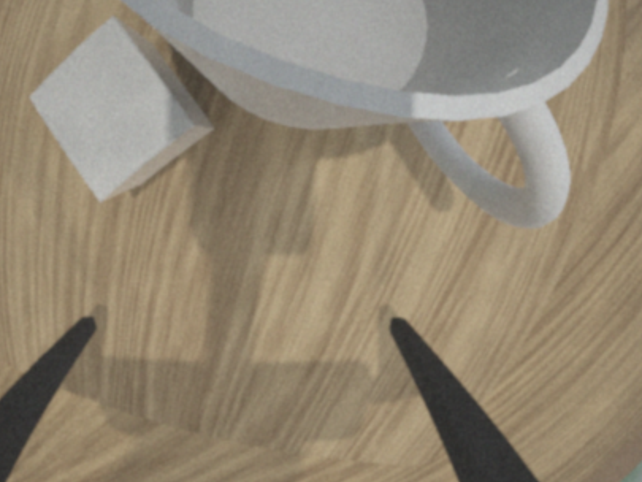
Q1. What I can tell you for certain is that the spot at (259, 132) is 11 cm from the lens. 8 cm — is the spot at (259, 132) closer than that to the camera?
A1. no

